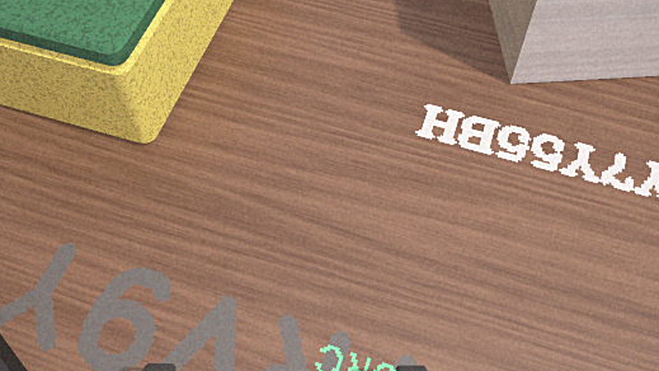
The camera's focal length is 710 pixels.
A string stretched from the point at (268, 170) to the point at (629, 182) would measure 9.2 centimetres.
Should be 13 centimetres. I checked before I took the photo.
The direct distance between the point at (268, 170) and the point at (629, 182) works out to 13 centimetres.
